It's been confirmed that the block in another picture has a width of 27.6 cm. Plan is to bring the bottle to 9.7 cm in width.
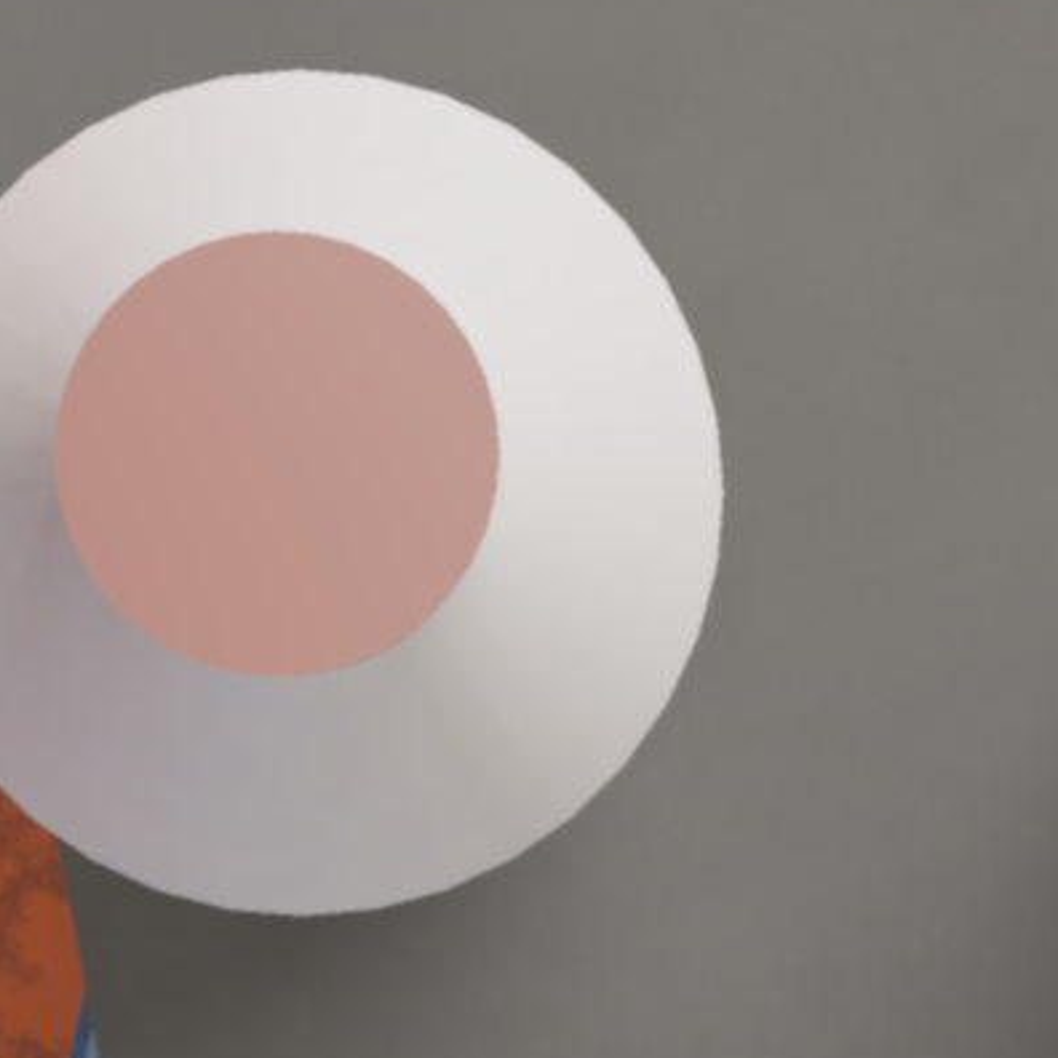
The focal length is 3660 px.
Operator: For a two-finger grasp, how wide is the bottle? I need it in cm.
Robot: 6.9
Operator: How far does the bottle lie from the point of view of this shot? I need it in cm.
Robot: 24.6
